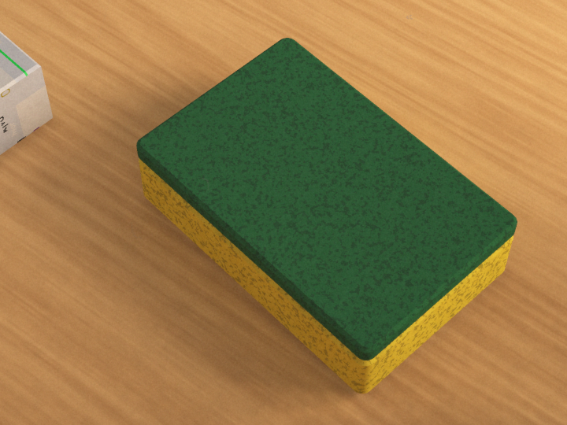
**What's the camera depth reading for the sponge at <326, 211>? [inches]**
13.4 inches

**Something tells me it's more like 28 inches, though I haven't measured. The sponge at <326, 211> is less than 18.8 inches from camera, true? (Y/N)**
Y

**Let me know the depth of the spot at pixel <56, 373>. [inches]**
13.4 inches

